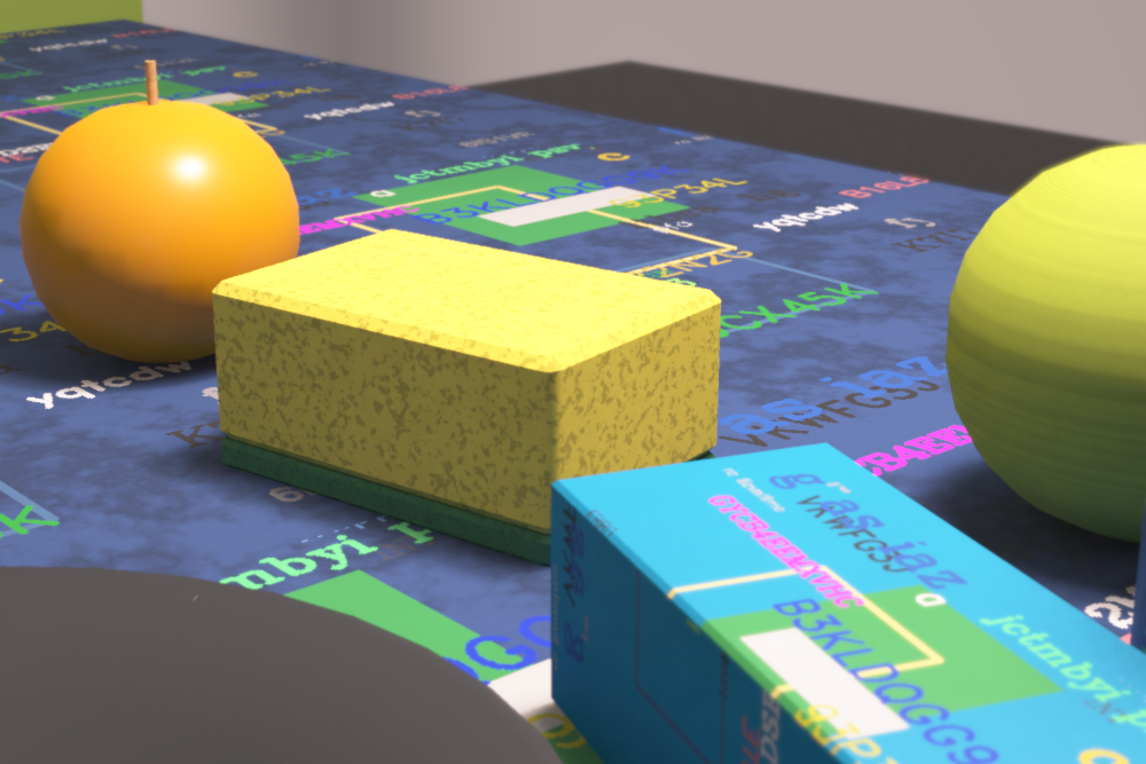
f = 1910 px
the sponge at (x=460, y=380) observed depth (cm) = 34.6
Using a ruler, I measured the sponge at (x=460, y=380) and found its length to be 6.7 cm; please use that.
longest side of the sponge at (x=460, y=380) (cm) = 6.7
